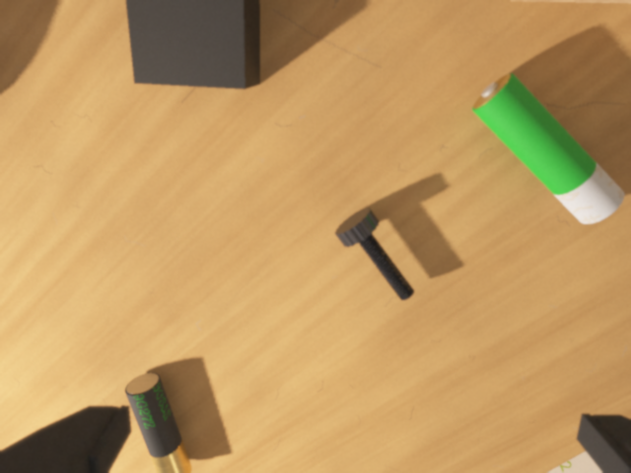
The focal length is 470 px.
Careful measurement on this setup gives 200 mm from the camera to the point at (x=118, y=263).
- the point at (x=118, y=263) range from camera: 200 mm
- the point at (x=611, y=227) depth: 168 mm
